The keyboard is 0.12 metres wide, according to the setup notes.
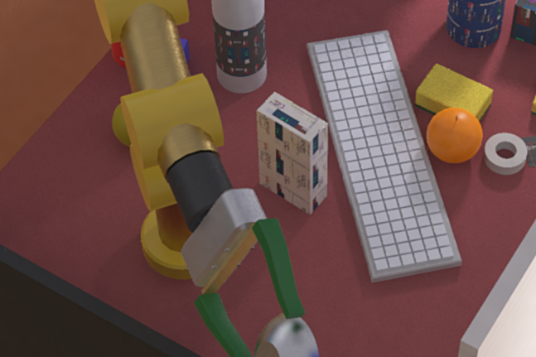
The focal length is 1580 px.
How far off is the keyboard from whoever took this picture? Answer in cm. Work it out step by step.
True size ≈ 12.0 cm (from the question)
Edge pixels: (339, 166), (423, 143)
Apparent size = √((423 − 339)² + (166 − 143)²) = 87 px
Depth = focal length × true size ÷ apparent size = 1580 × 12.0 ÷ 87 = 217.9 cm
